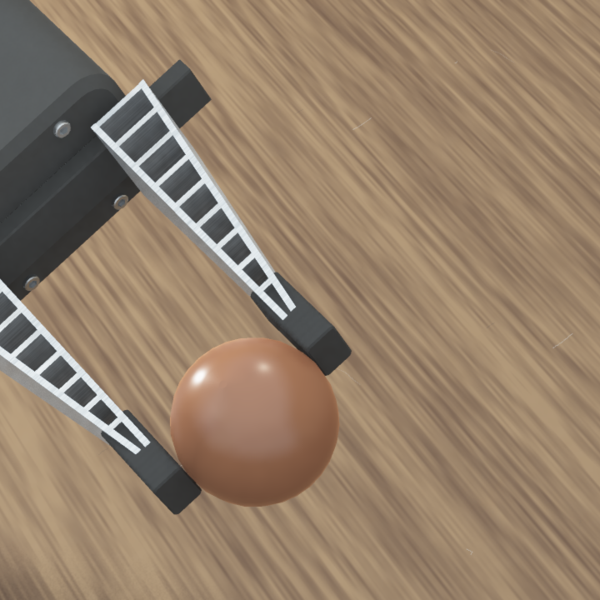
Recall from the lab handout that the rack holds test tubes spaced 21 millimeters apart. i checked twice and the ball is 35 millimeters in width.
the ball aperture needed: 35 millimeters
